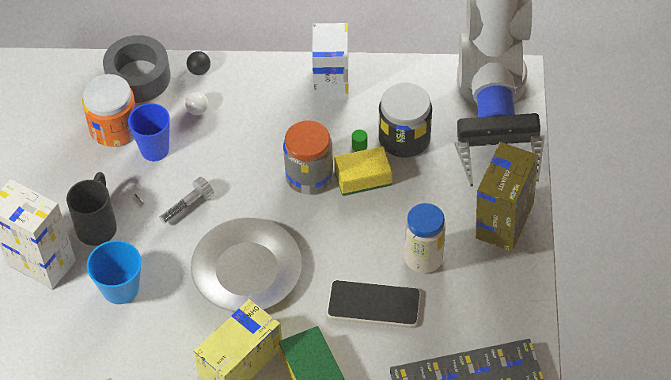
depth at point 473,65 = 8.2 feet
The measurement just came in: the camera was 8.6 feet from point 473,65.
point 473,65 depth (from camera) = 8.6 feet
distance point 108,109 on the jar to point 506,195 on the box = 2.3 feet
